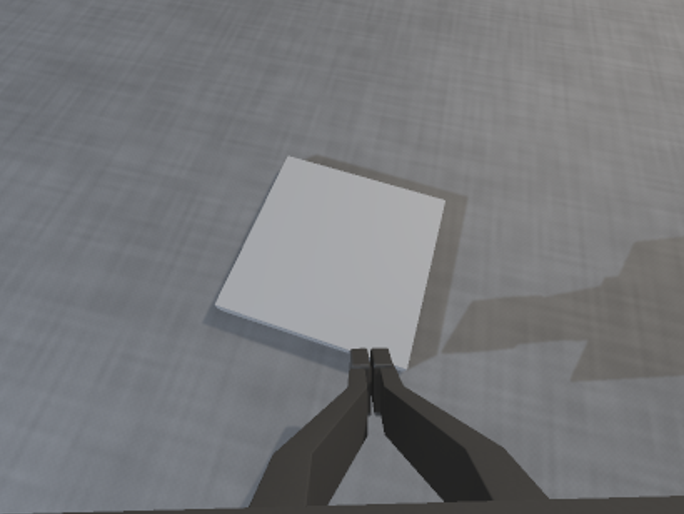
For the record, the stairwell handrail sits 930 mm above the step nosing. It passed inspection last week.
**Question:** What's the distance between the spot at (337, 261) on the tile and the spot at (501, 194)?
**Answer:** 111 mm.

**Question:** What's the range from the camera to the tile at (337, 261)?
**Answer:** 185 mm.

